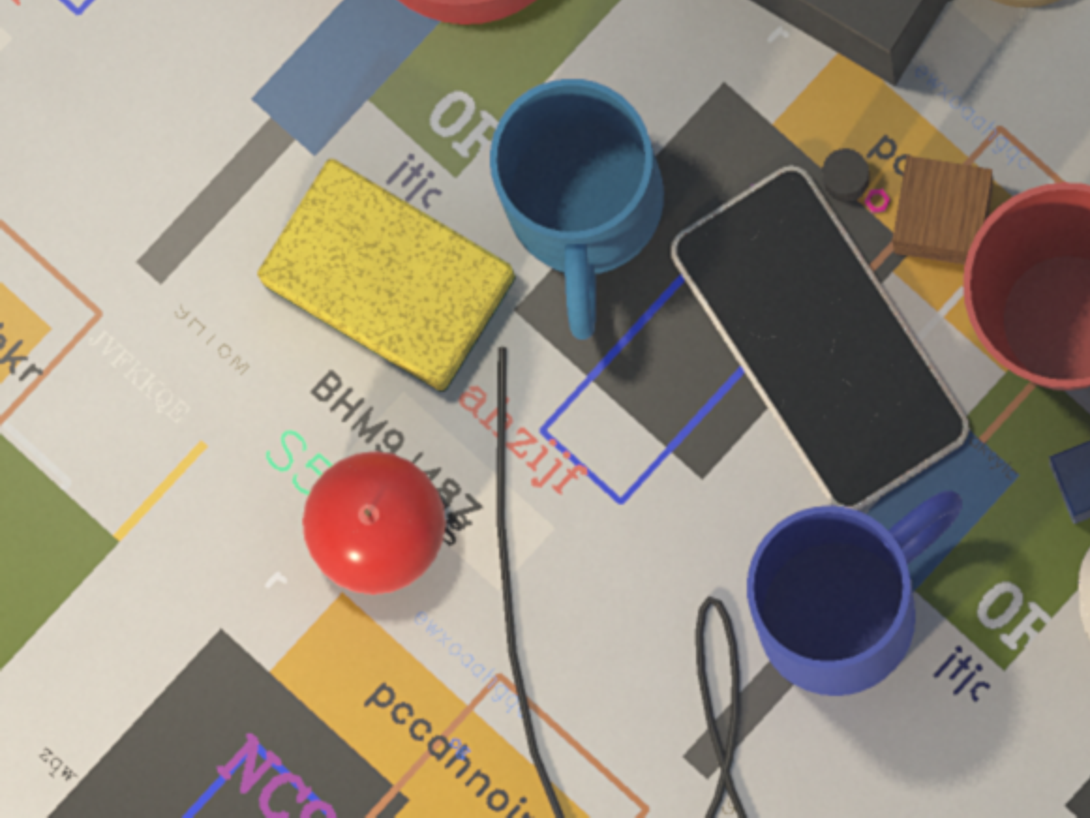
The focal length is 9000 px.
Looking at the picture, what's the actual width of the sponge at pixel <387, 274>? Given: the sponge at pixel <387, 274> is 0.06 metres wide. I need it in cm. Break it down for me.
Real size = 6.0 cm (given)
There's nothing to calculate: the width is 6.0 cm.
